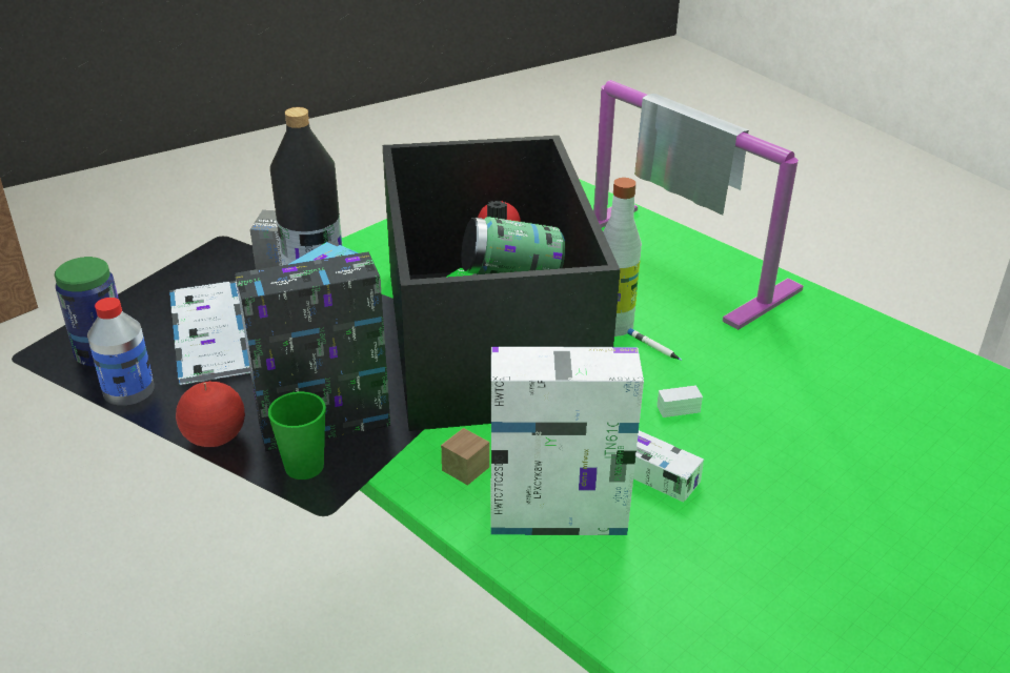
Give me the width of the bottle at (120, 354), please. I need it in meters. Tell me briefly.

0.06 meters, roughly.

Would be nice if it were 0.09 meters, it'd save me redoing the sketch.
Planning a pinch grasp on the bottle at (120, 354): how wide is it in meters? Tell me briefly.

0.06 meters

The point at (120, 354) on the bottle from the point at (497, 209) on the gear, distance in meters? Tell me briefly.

Around 0.54 meters, point to point.

